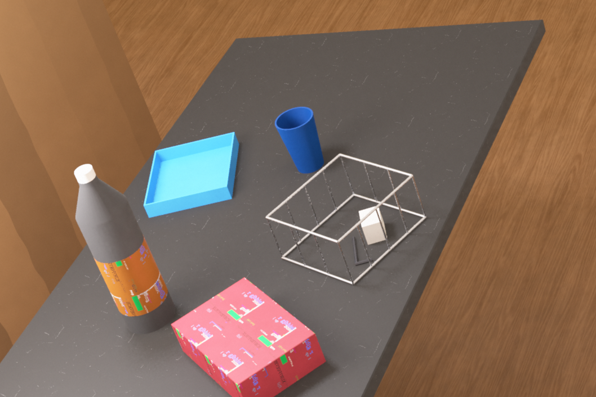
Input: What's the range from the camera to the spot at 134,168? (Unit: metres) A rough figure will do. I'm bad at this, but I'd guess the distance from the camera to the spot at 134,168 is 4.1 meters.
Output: approximately 3.6 meters
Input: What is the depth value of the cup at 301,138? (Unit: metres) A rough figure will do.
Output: approximately 2.8 meters
